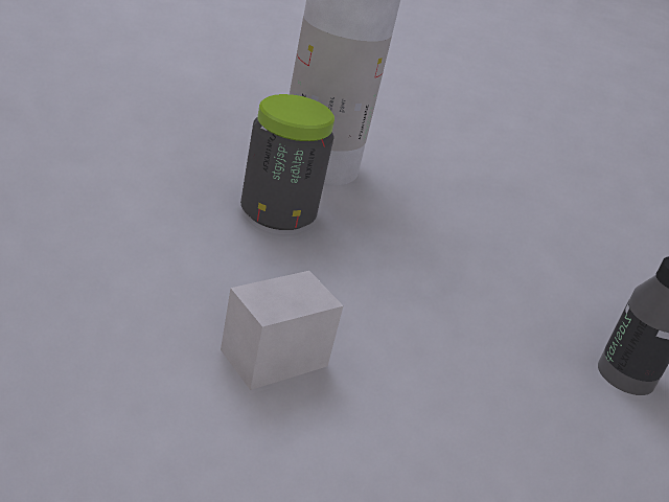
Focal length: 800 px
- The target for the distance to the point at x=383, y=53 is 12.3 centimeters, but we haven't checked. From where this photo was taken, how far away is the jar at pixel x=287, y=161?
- The camera depth at the jar at pixel x=287, y=161 is 68.4 centimeters.
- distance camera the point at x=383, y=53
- The point at x=383, y=53 is at a depth of 76.2 centimeters.
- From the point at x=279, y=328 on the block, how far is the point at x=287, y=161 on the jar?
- In the real scene, the point at x=279, y=328 on the block and the point at x=287, y=161 on the jar are separated by 20.2 centimeters, point to point.
